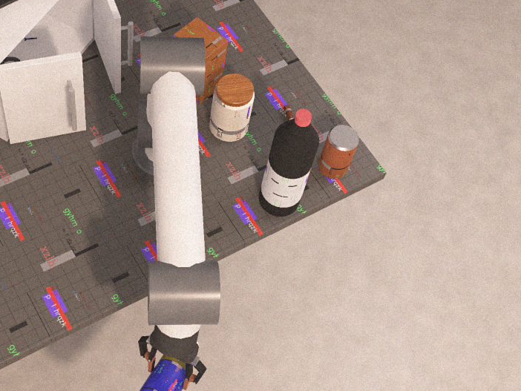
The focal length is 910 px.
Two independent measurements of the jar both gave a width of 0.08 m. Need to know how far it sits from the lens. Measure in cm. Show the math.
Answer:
Physical size = 8.0 cm (given)
Endpoints: (212, 103), (251, 111)
Apparent size = sqrt((251 - 212)**2 + (111 - 103)**2) = 40 px
Depth = focal length * physical size / apparent size = 910 * 8.0 / 40 = 182.0 cm
